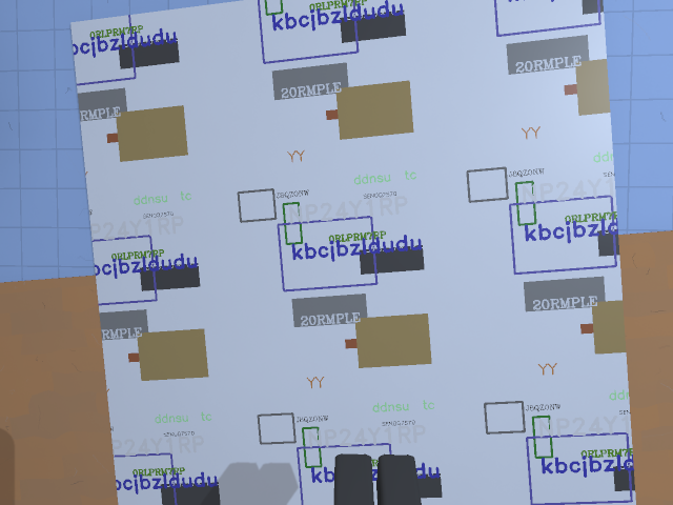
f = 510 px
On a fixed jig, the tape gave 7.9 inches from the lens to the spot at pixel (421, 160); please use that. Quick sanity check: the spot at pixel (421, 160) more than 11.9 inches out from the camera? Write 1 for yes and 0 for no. 0
